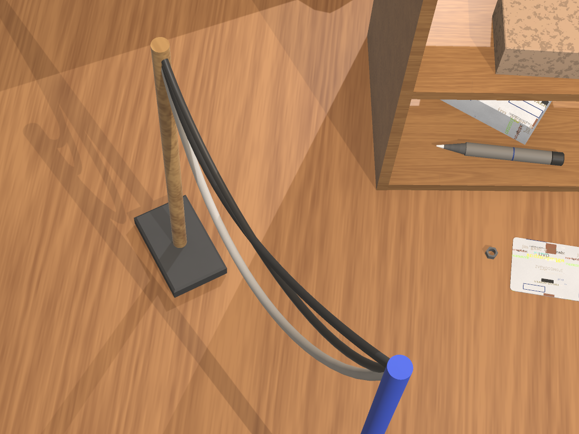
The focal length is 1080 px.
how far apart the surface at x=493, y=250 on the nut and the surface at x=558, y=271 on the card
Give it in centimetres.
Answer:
6.1
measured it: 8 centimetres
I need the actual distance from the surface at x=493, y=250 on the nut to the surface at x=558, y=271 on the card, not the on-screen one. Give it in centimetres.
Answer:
8
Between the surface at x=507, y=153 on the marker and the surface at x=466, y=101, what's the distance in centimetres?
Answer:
8.4
